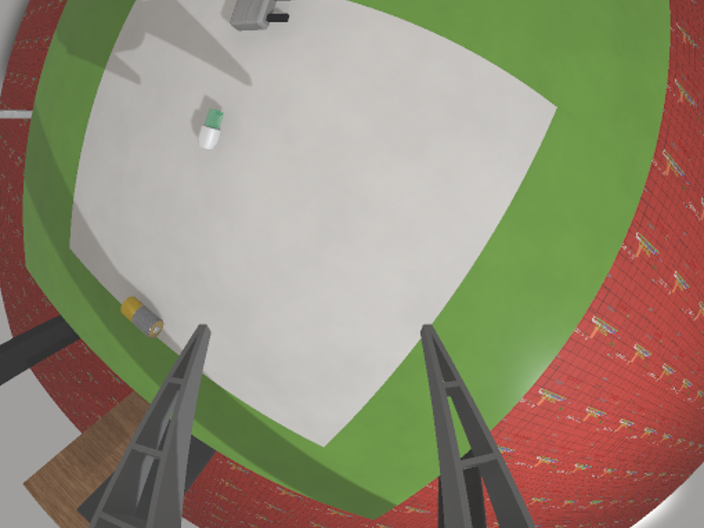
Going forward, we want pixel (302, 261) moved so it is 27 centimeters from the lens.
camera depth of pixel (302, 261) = 23 centimeters
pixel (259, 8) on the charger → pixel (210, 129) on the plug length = 10.7 centimeters
